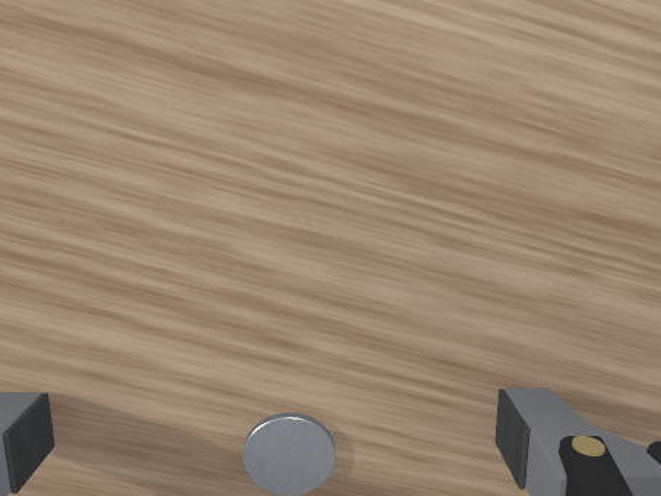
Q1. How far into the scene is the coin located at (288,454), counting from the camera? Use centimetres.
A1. Relative to the camera, the coin located at (288,454) sits at a depth of 11.3cm.

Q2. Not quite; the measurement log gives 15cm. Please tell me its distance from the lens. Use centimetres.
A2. Along the camera's viewing axis, the coin located at (288,454) is 15cm out.

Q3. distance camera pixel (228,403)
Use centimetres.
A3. The camera is separated from pixel (228,403) by 14.8cm.

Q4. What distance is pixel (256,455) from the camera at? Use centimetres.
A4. Along the camera's viewing axis, pixel (256,455) is 15cm out.

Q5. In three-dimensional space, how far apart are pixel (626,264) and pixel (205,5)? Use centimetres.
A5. The direct distance between pixel (626,264) and pixel (205,5) works out to 11.9cm.

